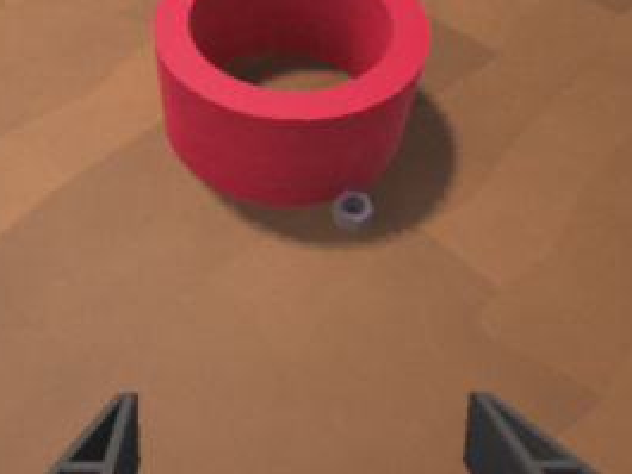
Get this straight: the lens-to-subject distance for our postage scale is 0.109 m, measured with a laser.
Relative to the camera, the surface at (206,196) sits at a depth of 0.242 m.
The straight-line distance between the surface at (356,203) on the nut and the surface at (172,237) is 0.07 m.
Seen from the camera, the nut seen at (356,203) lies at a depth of 0.244 m.
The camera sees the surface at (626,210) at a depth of 0.26 m.
